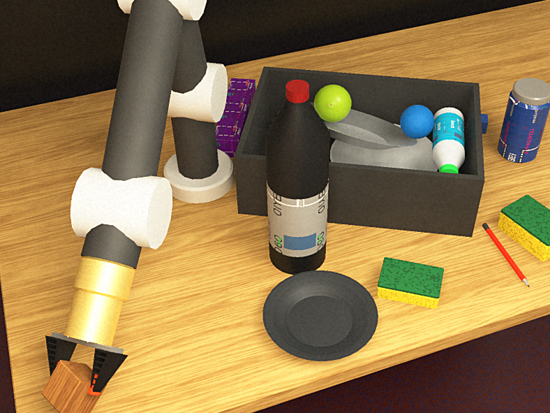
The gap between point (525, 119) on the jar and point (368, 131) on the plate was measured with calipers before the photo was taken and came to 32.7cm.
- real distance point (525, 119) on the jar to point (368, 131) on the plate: 32.7cm
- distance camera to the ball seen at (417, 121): 151.2cm
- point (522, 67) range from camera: 191.4cm
